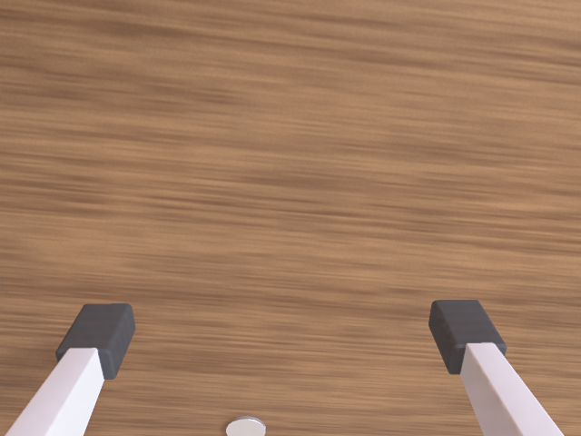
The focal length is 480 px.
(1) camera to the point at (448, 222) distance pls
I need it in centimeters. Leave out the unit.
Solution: 17.4
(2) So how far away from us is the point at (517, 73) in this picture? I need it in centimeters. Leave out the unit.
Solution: 14.5
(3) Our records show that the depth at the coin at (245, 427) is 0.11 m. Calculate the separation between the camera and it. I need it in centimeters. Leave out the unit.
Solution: 11
